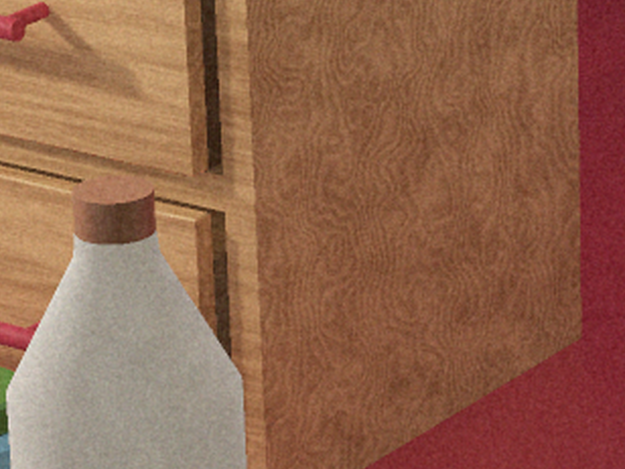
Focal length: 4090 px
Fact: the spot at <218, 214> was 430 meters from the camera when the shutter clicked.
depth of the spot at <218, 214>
I think there's been a mix-up: it looks like 2.27 meters, not 430 meters.
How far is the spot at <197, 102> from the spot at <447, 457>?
0.25 meters
